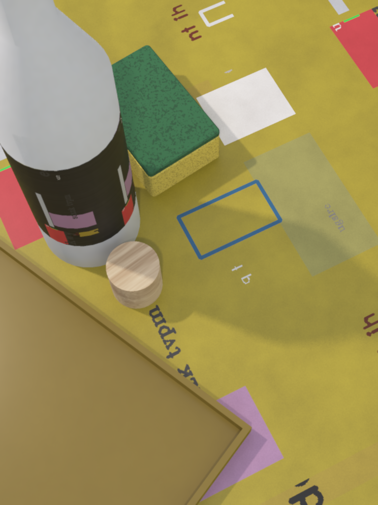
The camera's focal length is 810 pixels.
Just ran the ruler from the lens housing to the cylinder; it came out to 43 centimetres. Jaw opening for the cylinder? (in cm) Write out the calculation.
Distance from the camera = 43.0 cm, as given
Endpoints: (110, 283), (159, 266)
Span in the image = √((159 − 110)² + (283 − 266)²) = 52 px
Physical span = distance from the camera × span in the image ÷ focal length = 43.0 × 52 ÷ 810 = 2.8 cm
